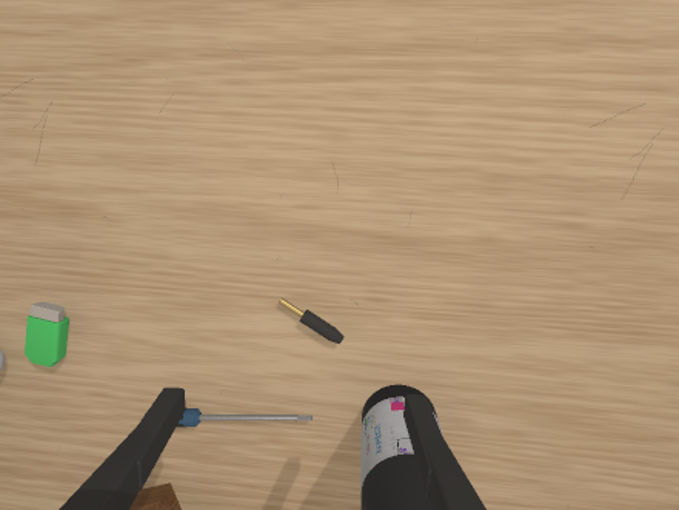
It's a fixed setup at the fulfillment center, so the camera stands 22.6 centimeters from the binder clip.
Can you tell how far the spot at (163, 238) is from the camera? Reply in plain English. 26.2 centimeters from the camera.
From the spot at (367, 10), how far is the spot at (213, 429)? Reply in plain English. They're about 29.2 centimeters apart.
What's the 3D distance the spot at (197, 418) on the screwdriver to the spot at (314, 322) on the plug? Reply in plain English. About 10.9 centimeters, straight-line.
